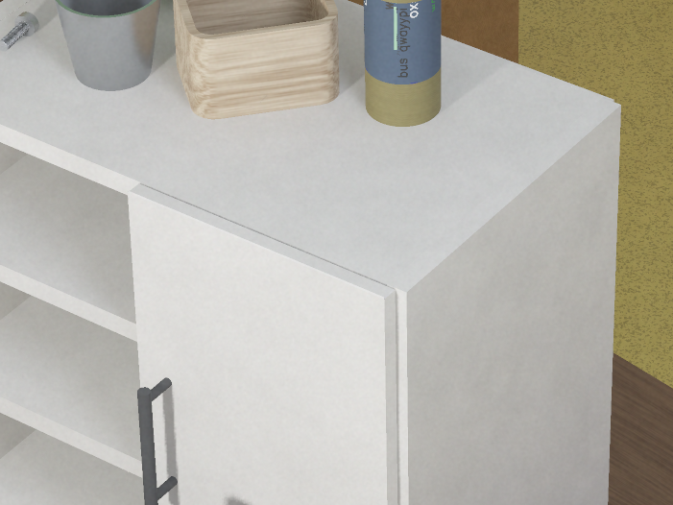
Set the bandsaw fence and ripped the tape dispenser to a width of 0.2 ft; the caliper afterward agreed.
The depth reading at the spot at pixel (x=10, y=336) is 10.4 ft.
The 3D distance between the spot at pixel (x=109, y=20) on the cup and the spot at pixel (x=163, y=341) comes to 0.8 ft.
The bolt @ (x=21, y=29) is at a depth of 9.9 ft.
